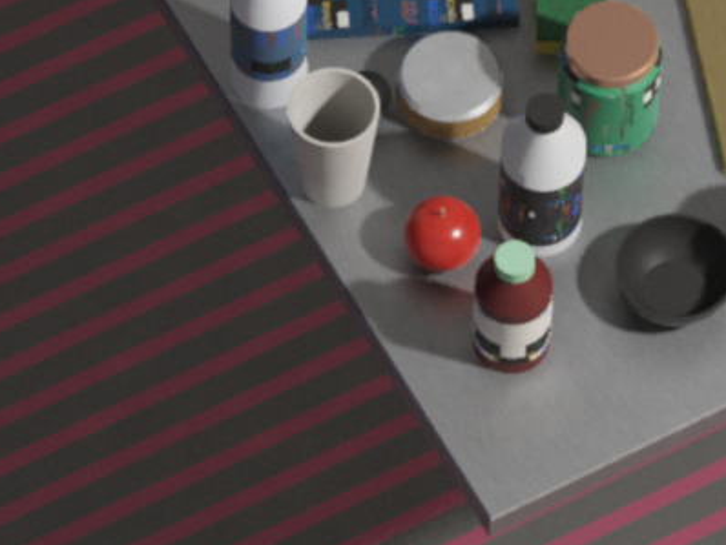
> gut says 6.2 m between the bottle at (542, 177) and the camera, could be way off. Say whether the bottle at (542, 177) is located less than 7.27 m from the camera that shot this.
Yes
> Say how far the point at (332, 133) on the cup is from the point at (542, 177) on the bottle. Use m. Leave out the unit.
0.21
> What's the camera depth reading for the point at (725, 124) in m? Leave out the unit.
5.16
